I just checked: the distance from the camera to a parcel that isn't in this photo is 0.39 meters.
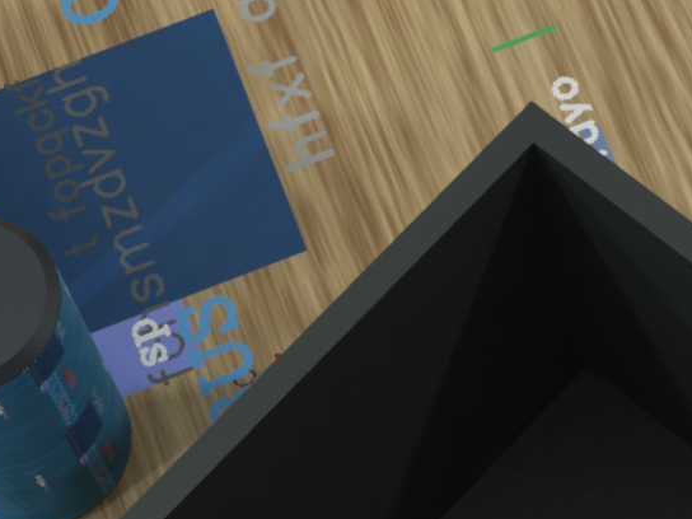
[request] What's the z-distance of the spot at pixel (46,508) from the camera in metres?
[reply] approximately 1.35 meters
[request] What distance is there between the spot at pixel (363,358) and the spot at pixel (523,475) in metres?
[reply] approximately 0.15 meters
